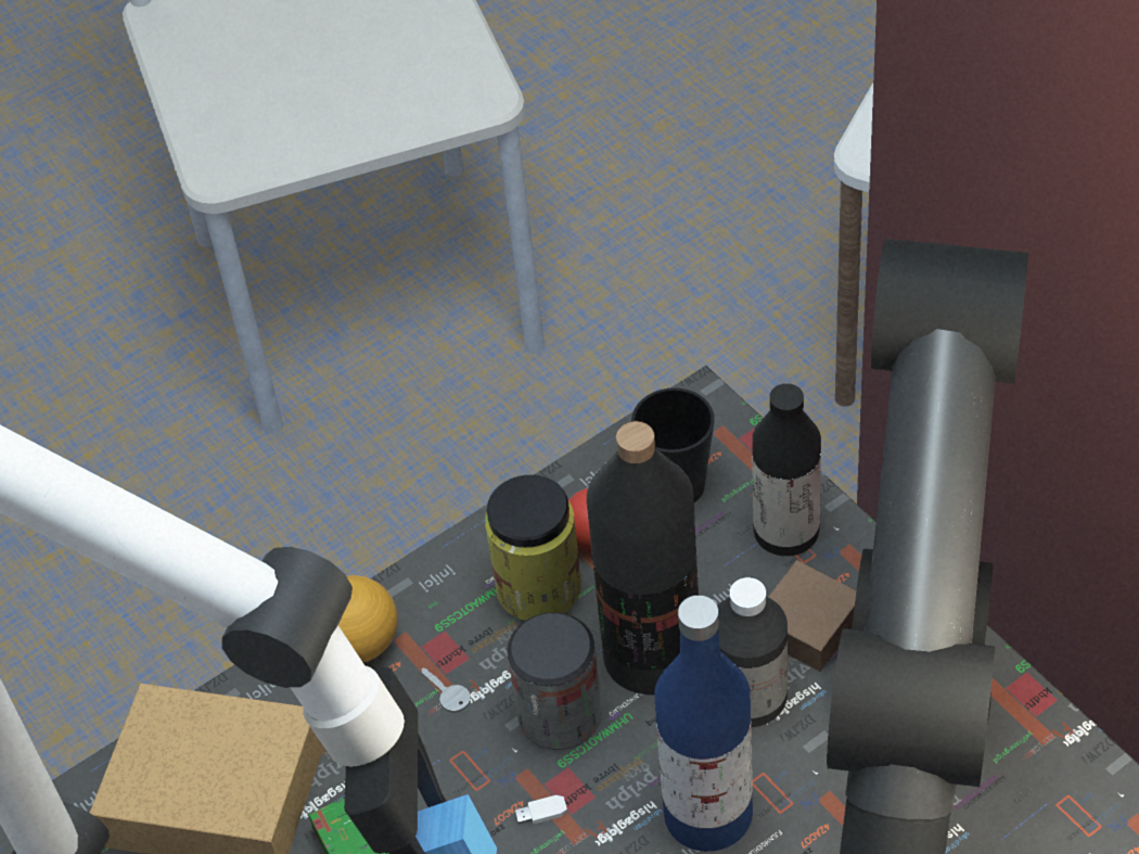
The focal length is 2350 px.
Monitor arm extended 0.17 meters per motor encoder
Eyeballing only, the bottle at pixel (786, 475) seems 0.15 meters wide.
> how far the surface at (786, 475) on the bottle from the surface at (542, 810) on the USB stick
0.36 meters
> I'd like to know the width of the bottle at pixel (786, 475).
0.06 meters
